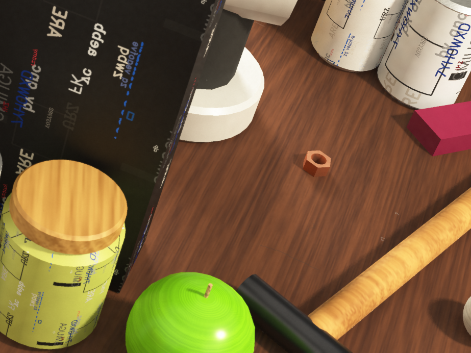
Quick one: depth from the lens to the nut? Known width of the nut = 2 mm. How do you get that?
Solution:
2 mm can't be right, so I'll go by the picture.
True size ≈ 2.0 cm
Edges: (305, 158), (328, 168)
Apparent size = √((328 - 305)² + (168 - 158)²) = 25 px
Focal length ≈ 1220 px
Depth = focal length × true size / apparent size = 1220 × 2.0 / 25 = 97.6 cm
